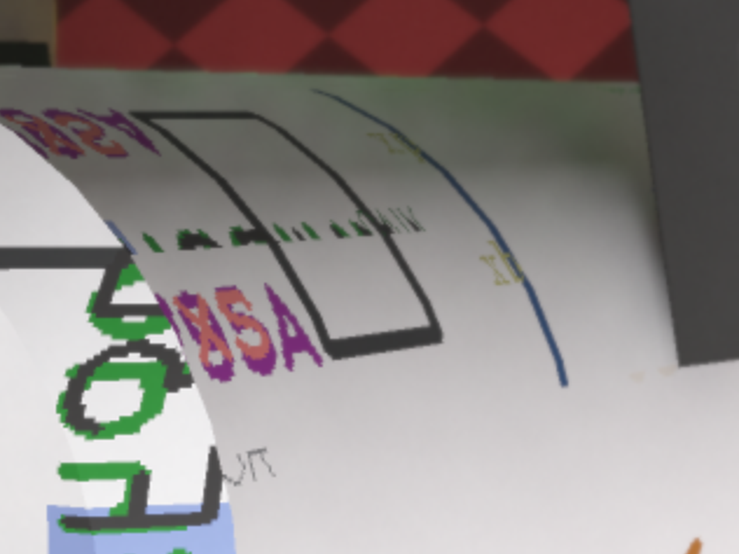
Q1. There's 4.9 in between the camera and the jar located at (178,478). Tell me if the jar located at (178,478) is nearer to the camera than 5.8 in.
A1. yes

